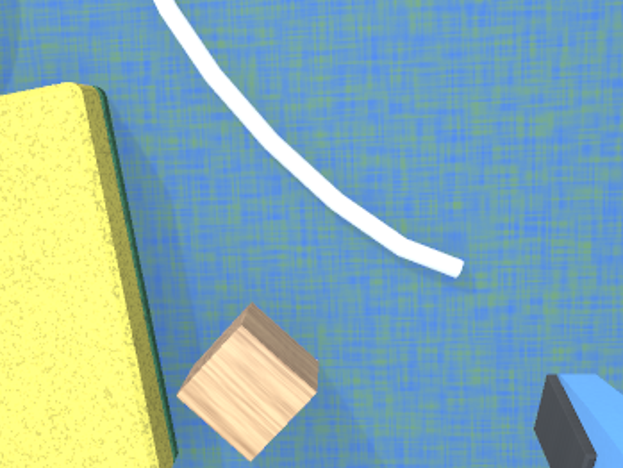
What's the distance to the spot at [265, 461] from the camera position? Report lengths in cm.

22.8

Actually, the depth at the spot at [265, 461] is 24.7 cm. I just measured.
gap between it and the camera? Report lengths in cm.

24.7

